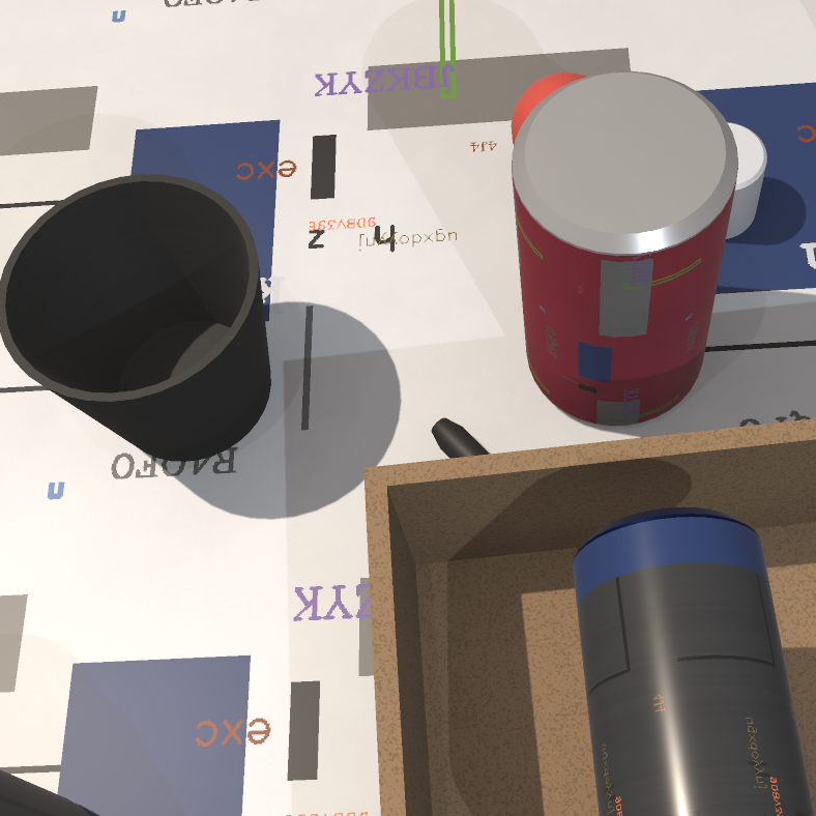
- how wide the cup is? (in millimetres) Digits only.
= 96
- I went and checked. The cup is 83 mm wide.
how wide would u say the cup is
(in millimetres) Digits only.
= 83
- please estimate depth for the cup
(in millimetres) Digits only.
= 409
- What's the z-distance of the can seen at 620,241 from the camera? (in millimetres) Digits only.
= 302
